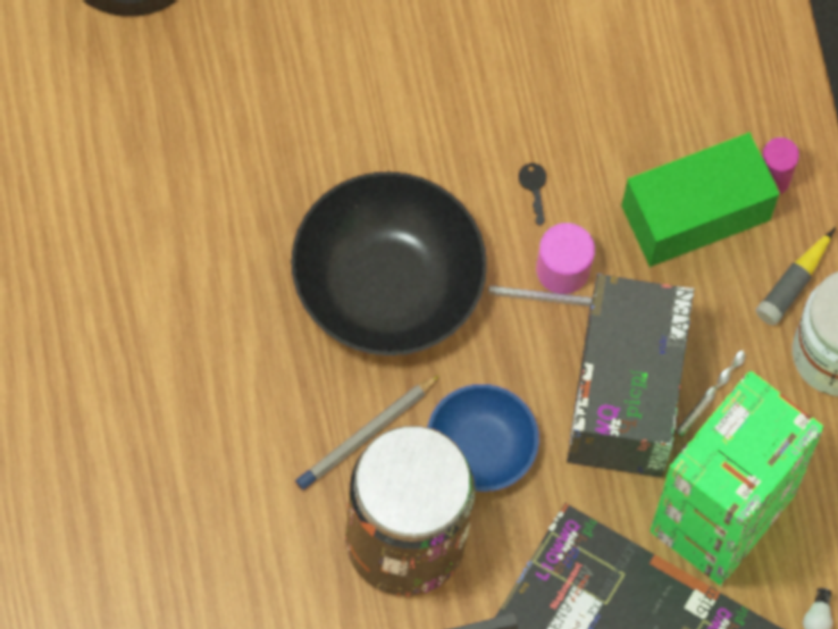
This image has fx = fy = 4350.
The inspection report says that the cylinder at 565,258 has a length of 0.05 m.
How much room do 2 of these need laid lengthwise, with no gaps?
0.1 m
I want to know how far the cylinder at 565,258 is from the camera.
2.97 m
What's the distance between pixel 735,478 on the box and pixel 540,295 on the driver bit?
0.25 m
